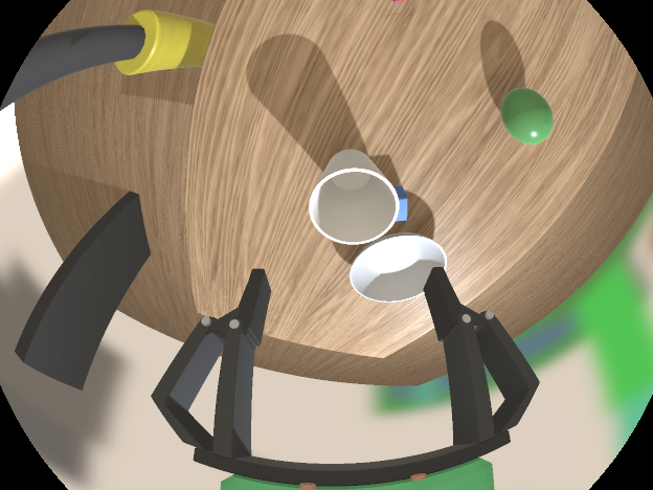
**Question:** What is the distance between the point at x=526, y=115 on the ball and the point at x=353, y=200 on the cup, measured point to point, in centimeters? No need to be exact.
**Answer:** 22 cm

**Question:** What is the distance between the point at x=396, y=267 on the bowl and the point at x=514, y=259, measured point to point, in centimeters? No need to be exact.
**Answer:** 26 cm

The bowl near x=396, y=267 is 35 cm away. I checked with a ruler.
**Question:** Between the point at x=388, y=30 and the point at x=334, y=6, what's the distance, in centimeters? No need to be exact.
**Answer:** 6 cm

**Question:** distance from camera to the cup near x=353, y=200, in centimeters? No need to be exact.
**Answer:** 25 cm

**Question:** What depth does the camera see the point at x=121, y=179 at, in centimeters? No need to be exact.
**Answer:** 117 cm

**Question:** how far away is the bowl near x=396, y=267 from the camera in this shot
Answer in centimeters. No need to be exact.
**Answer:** 35 cm

